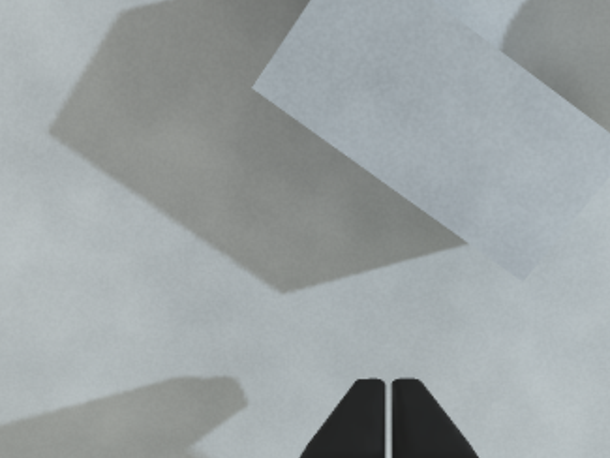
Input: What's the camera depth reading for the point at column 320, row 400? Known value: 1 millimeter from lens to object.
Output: That 1 millimeter doesn't fit this picture. I'd estimate 205 millimeters.
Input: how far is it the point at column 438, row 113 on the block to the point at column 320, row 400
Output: 85 millimeters
